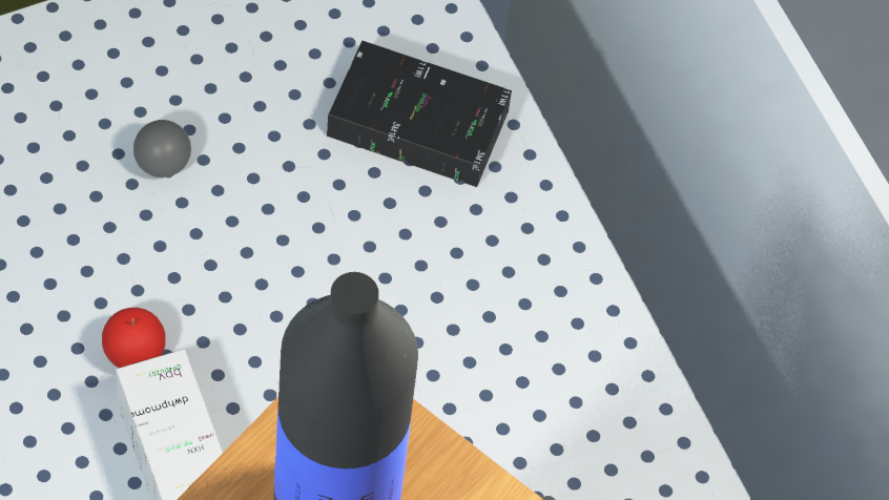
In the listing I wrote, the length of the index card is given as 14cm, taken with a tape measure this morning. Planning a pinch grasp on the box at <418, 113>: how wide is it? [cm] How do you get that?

Distance ~ 306.9 cm
Edges: (402, 160), (434, 64)
Size in the image = sqrt((434 - 402)**2 + (160 - 64)**2) = 101 px
Focal length ~ 3120 px
Actual size = distance * size in the image / focal length = 306.9 * 101 / 3120 = 9.9 cm
